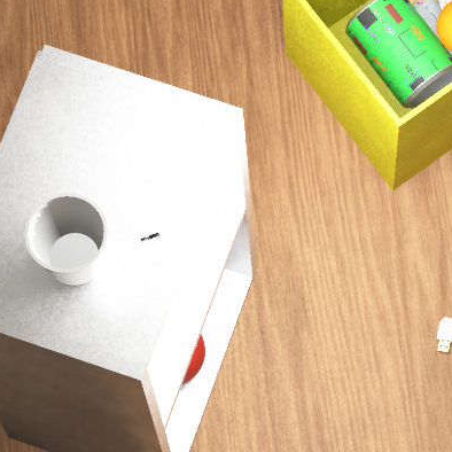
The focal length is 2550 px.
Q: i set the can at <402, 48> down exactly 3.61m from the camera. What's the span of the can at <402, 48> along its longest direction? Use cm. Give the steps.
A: Depth ≈ 361.0 cm (your figure)
Edges: (367, 4), (435, 92)
Apparent span = √((435 − 367)² + (92 − 4)²) = 111 px
Real span = depth × apparent span / focal length = 361.0 × 111 / 2550 = 15.7 cm
